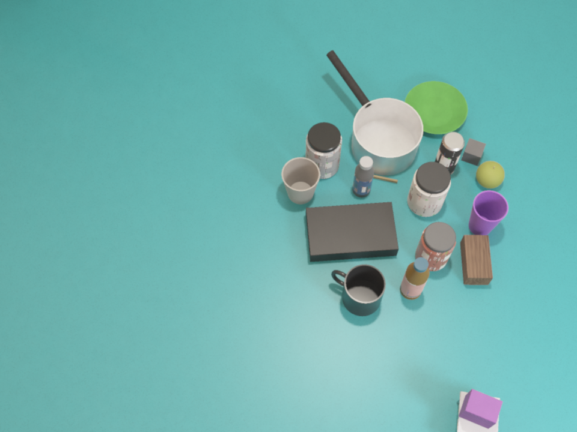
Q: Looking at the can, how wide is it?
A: 0.05 m wide.
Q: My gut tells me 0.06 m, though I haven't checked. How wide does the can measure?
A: Something like 0.05 m.
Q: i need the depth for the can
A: The depth is 1.73 m.
